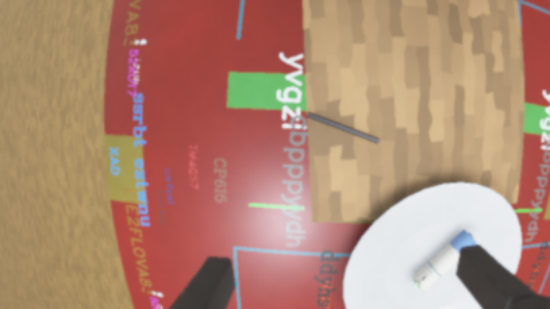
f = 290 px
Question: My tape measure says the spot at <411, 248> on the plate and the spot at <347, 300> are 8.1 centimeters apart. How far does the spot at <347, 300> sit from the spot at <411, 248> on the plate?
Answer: 8.1 centimeters

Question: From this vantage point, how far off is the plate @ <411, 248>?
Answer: 25.3 centimeters

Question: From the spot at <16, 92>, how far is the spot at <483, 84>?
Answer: 185 centimeters

